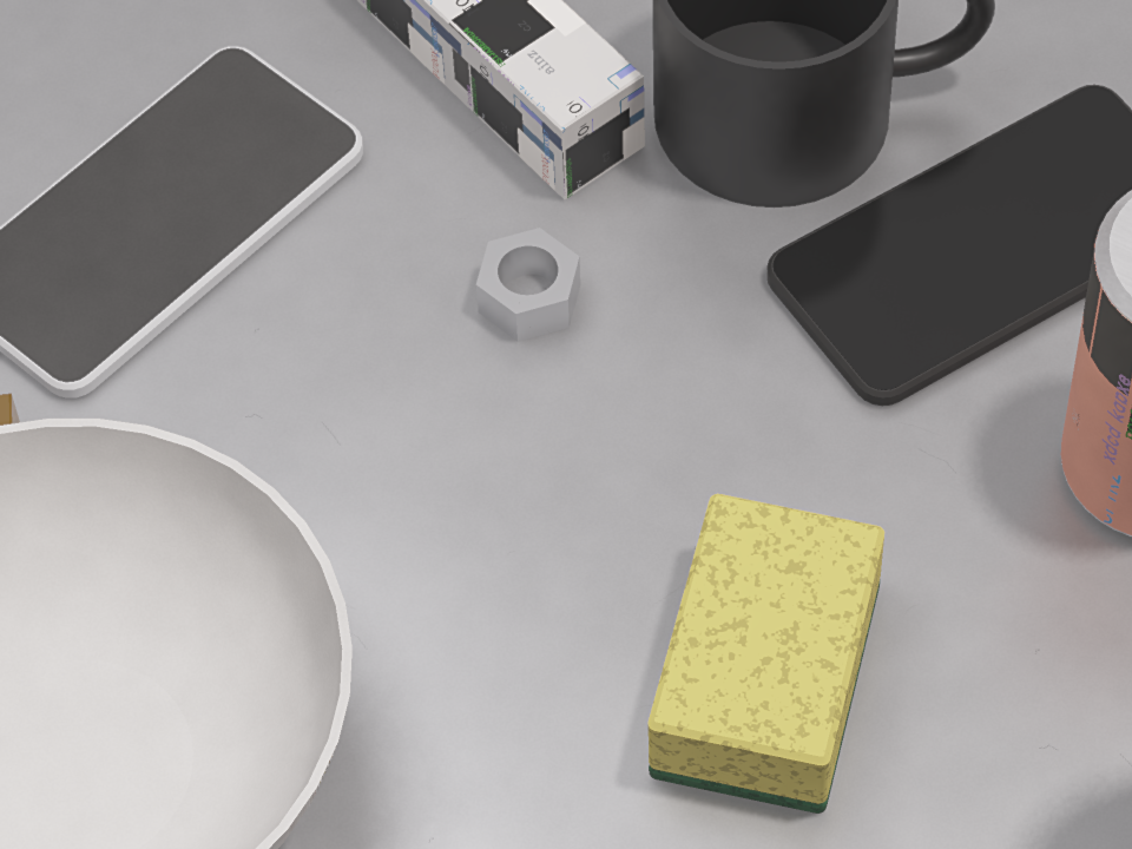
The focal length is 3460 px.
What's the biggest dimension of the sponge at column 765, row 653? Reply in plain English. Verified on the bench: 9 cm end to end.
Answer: The answer is 9 cm.
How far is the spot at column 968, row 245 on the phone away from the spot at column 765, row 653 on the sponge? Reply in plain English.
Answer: I get 18.7 cm.
